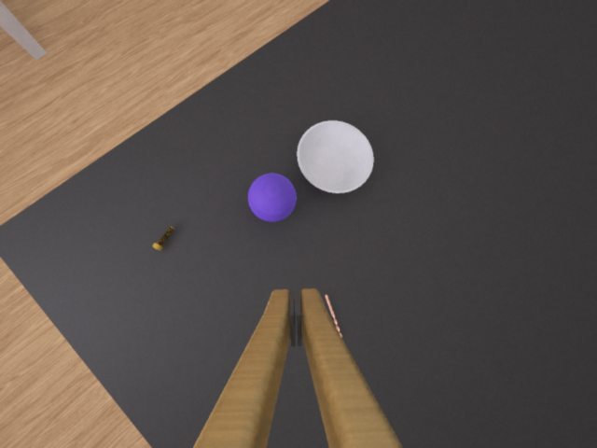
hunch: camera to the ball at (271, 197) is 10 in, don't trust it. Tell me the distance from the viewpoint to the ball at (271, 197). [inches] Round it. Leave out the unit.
14
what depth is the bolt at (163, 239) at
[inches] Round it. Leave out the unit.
15
